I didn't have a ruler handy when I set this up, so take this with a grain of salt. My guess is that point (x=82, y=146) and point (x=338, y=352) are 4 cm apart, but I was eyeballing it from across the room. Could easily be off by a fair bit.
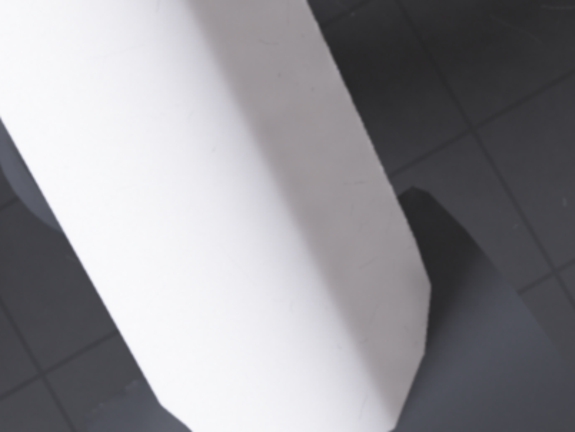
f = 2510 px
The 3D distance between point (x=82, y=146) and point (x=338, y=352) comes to 5 cm.
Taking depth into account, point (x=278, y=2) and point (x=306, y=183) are 3 cm apart.
